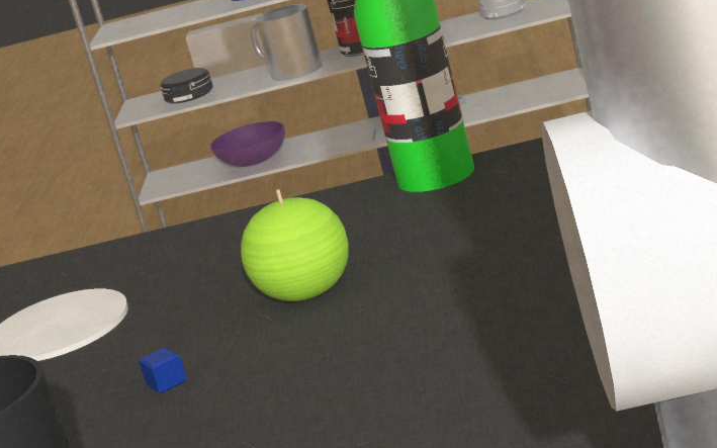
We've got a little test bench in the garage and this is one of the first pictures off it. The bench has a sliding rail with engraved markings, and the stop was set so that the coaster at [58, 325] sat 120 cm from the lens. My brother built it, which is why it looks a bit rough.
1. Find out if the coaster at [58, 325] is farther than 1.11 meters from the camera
Yes.
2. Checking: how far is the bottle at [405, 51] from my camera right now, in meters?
1.242
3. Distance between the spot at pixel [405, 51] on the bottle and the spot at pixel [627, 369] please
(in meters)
0.692
